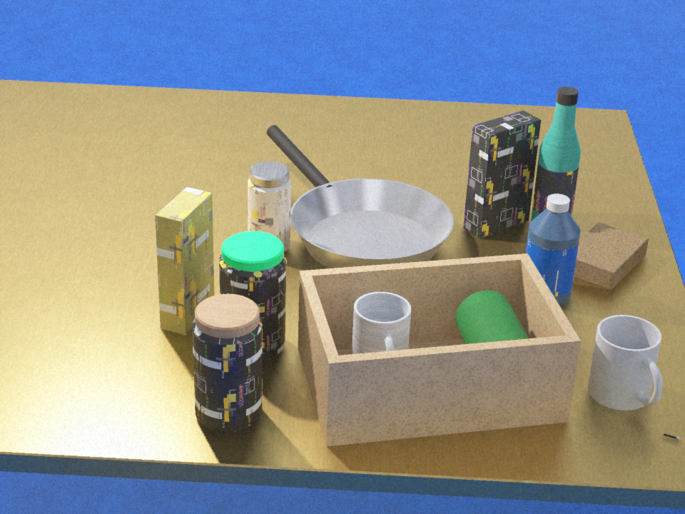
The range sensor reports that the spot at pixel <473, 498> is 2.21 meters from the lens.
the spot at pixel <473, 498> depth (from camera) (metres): 2.21
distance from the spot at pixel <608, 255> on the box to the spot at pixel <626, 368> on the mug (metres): 0.3
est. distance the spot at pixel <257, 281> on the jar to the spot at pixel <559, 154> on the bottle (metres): 0.49
